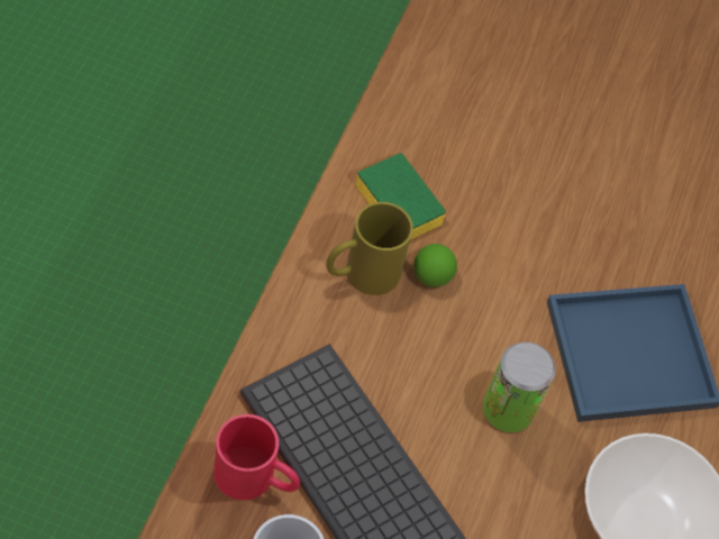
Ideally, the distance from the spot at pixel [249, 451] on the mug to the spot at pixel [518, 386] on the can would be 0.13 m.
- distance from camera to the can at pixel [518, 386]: 1.72 m.
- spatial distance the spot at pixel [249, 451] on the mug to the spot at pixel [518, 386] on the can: 0.33 m.
